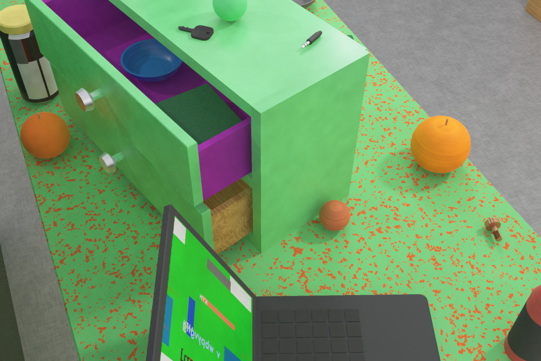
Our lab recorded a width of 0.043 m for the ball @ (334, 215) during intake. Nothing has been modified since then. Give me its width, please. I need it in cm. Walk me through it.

True span = 4.3 cm (given)
Answer: 4.3 cm
